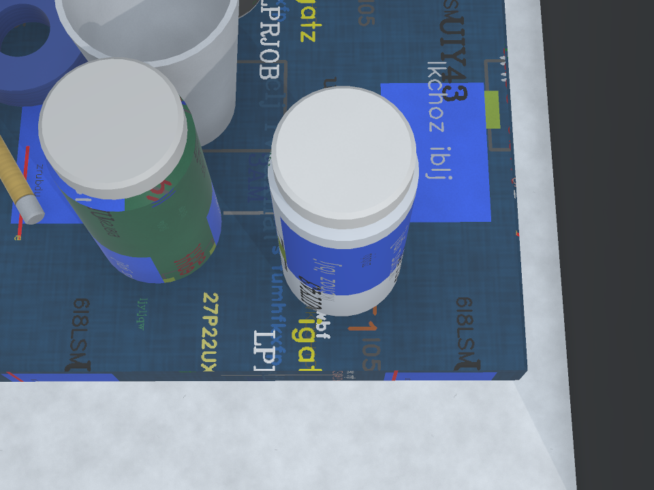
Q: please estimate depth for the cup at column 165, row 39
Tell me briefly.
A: 54.9 cm.
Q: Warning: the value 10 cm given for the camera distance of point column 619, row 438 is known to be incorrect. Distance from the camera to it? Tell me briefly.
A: It's roughly 117.4 cm from the lens.
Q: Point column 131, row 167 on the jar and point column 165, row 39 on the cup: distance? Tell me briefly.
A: It's about 16.2 cm.
